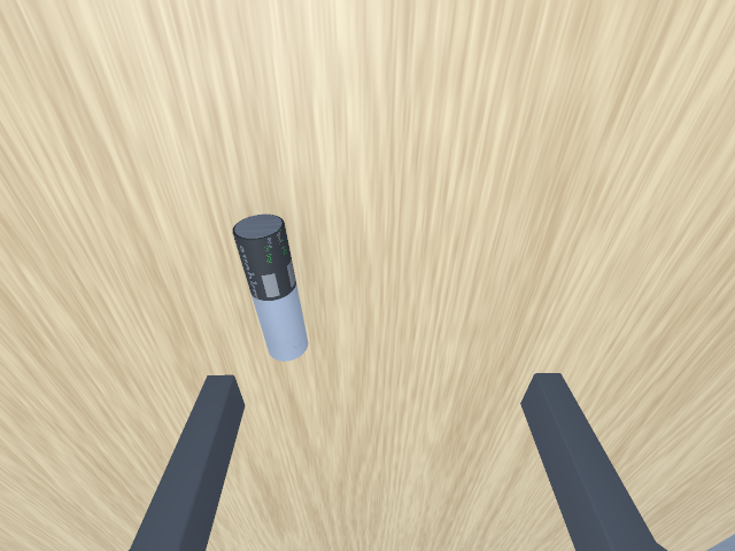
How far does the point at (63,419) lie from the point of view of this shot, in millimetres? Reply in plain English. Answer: The z-distance from the camera to the point at (63,419) is 169 mm.
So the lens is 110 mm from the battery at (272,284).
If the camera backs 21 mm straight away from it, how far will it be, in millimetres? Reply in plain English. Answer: It works out to 131 mm.
